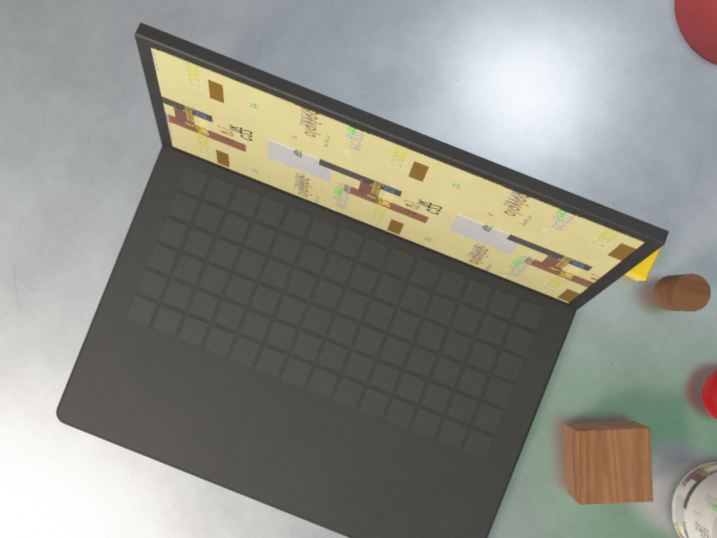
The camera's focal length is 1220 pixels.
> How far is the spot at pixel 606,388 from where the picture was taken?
That's 84.9 centimeters.
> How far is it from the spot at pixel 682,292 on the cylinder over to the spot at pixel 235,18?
It's about 35.8 centimeters.
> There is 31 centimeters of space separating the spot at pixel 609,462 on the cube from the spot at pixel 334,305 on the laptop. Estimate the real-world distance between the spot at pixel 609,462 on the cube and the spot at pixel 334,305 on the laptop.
No need to estimate: it's 31 centimeters.
